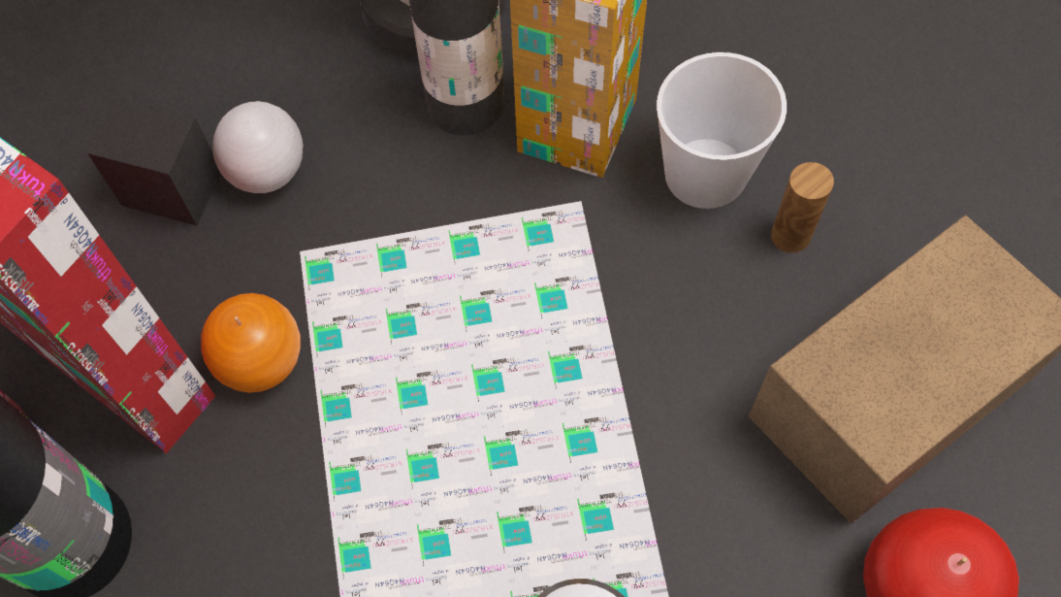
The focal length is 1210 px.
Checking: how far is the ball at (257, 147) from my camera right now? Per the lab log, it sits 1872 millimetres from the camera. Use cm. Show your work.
Distance: about 187.2 cm, as given
No estimate is needed, so the answer is 187.2 cm.
